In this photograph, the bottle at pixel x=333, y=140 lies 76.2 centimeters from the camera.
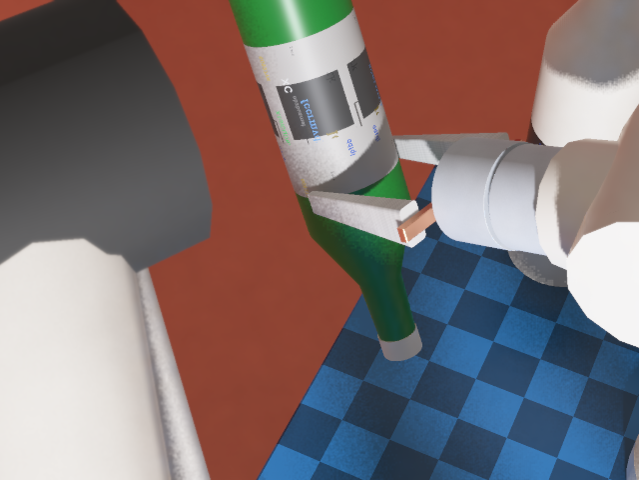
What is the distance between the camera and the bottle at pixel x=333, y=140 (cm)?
76.2
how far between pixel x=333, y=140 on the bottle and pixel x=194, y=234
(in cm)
43.8
